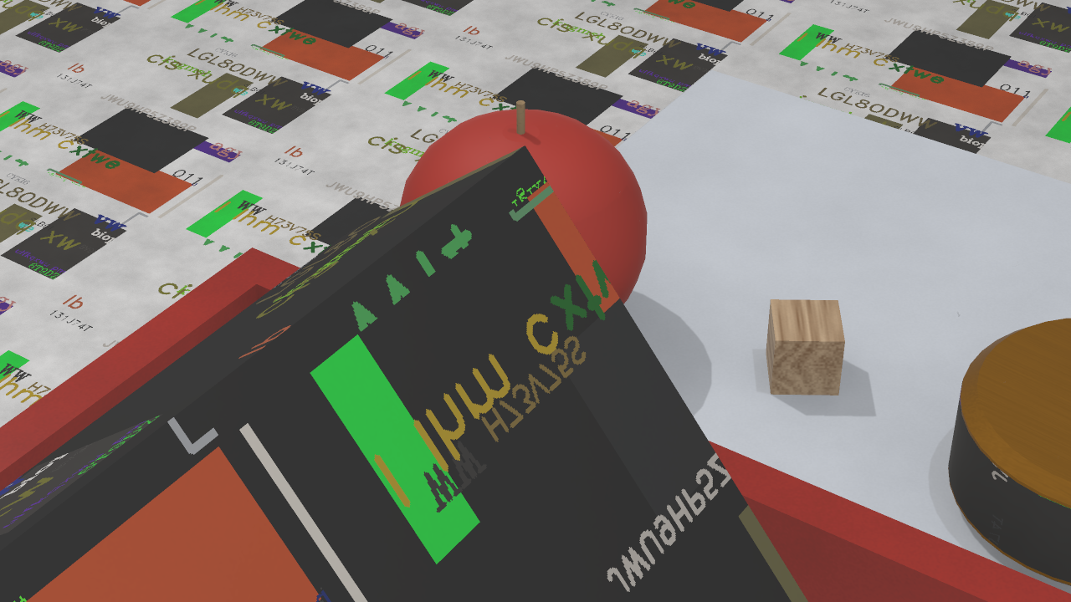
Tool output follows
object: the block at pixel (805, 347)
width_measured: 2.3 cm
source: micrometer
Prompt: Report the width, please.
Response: That's given as 2.3 cm.

